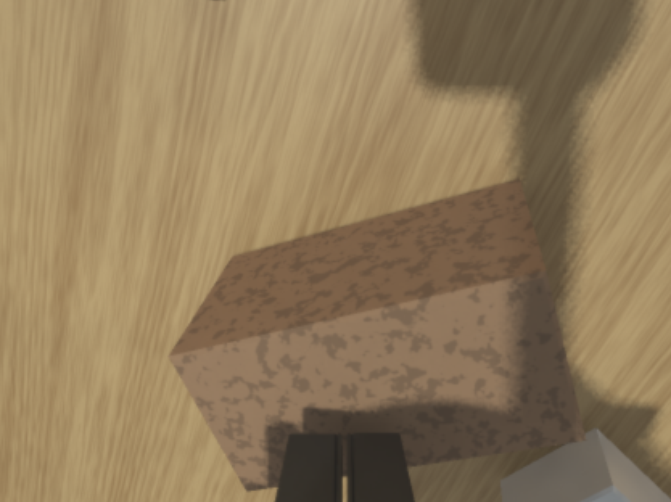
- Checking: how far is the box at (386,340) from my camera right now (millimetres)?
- 117 mm.
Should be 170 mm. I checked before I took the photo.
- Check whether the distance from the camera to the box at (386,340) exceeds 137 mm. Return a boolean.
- True
